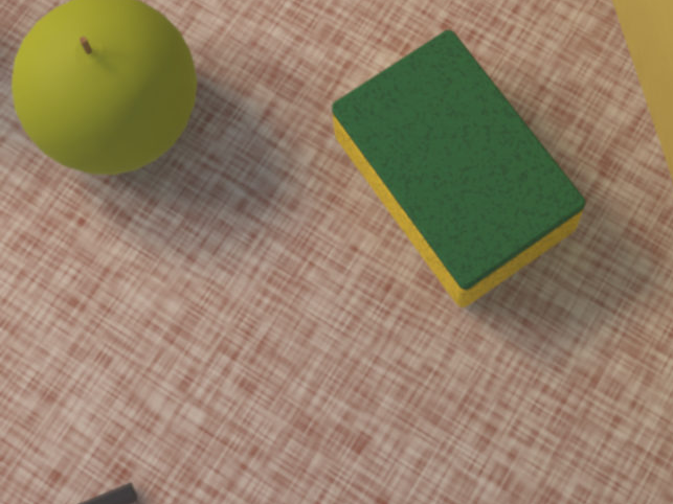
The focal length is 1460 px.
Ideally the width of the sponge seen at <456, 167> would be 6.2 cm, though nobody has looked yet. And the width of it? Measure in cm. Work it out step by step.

Distance ≈ 54.7 cm
Opposite edges: (390, 213), (520, 118)
Size in the image = sqrt((520 - 390)^2 + (213 - 118)^2) = 161 px
Physical size = distance * size in the image / focal length = 54.7 * 161 / 1460 = 6.0 cm
